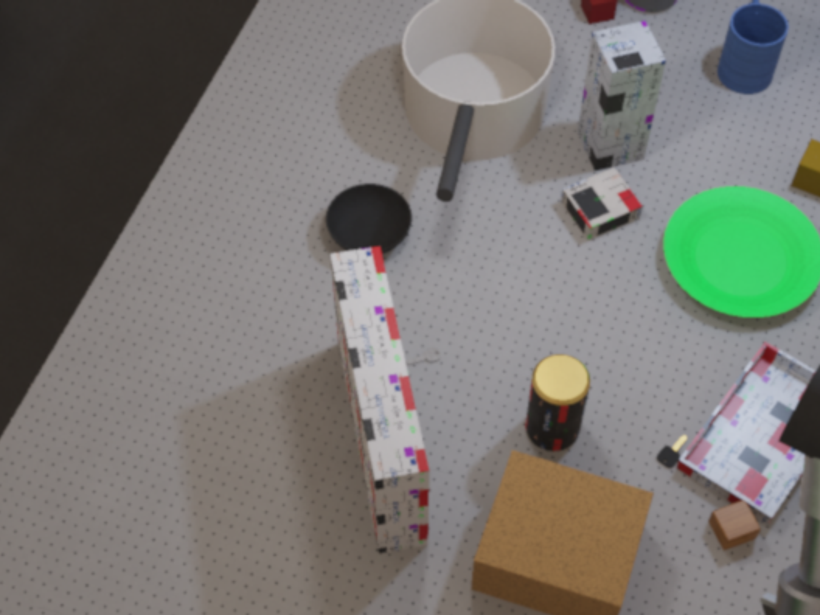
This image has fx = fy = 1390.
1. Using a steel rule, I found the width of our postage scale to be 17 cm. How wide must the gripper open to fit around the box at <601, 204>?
About 9 cm.
